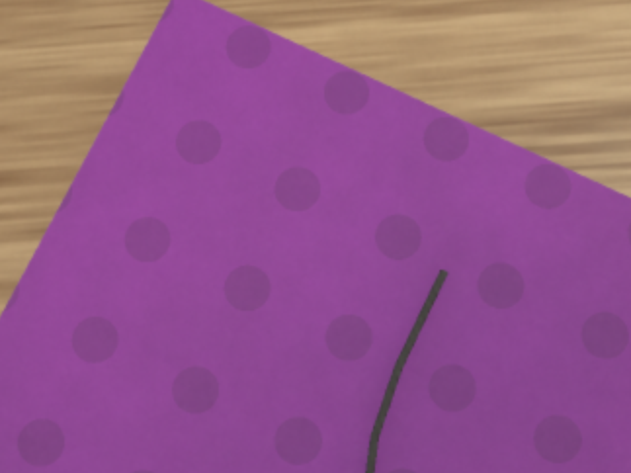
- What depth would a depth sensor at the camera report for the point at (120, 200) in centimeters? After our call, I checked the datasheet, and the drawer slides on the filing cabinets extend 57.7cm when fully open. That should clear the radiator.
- 40.4cm.
